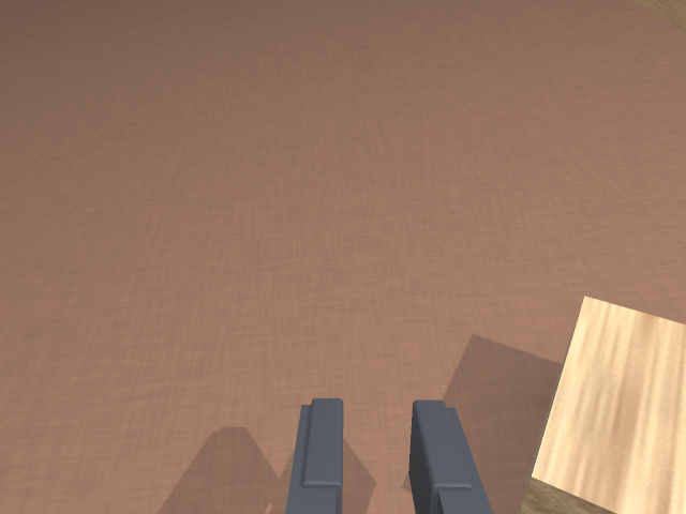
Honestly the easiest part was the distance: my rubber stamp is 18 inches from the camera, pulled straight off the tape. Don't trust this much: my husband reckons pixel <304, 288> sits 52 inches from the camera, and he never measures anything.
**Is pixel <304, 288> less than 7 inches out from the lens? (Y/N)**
N

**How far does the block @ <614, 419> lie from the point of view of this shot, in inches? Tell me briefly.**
I'd estimate 5 inches.

